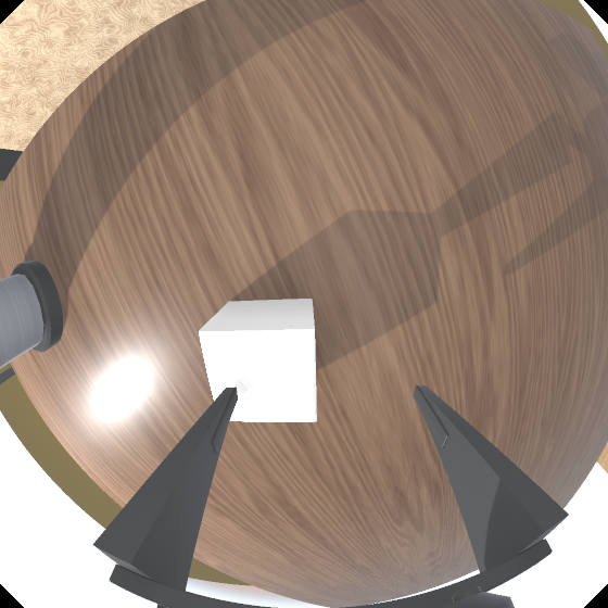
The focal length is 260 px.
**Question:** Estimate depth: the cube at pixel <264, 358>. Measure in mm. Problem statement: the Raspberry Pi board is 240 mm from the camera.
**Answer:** 111

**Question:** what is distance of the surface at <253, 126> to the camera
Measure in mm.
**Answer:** 127

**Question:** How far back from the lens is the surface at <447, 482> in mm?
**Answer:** 218

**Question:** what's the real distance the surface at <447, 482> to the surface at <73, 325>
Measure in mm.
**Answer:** 426

